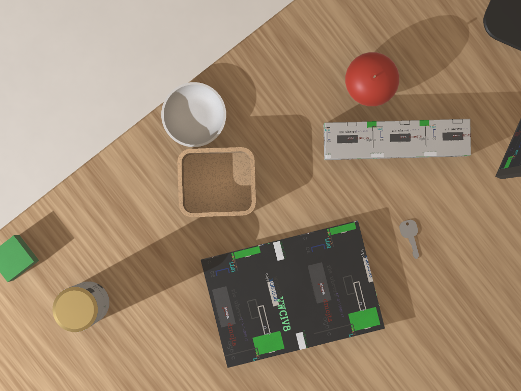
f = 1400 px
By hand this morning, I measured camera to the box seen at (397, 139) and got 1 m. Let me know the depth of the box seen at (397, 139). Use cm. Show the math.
Distance from the camera = 100.0 cm (from the question)
Answer: 100.0 cm
